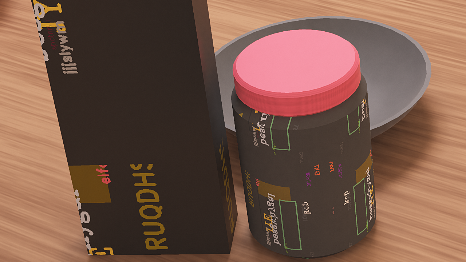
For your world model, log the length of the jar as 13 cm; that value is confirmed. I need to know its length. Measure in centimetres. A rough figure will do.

13 cm

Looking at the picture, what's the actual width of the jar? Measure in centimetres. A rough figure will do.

Approximately 7 cm

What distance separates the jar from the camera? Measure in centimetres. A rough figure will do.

Approximately 75 cm

